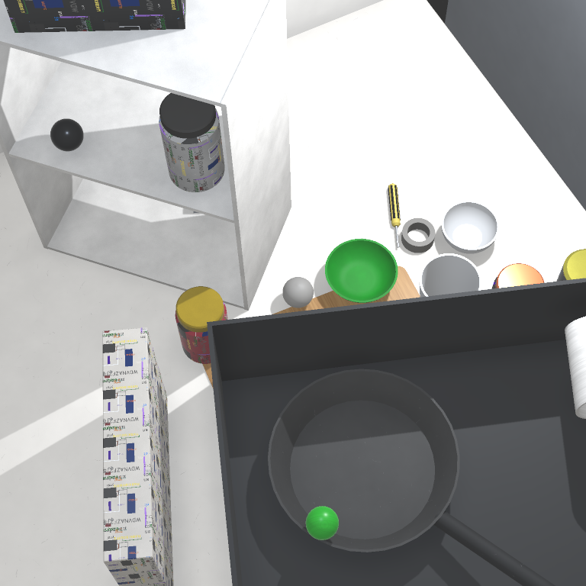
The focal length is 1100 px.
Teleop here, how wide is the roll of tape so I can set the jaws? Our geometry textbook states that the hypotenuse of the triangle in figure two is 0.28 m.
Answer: About 0.05 m.
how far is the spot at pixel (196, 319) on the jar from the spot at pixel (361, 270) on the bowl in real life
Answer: The distance is about 0.27 m.
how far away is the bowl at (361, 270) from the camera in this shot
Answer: Looks like 1.55 m.
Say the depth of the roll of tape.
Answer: It's about 1.58 m away.
